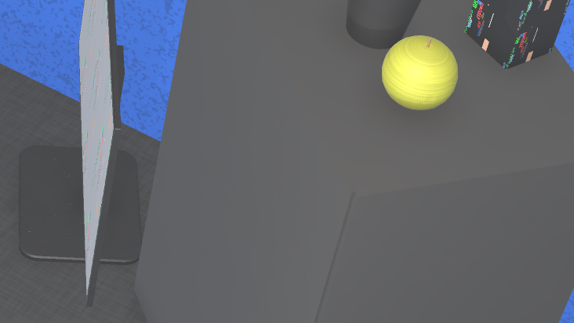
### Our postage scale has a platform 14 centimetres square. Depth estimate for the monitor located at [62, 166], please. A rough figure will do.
about 257 centimetres

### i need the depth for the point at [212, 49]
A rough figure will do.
about 203 centimetres

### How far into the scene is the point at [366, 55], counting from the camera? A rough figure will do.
about 189 centimetres

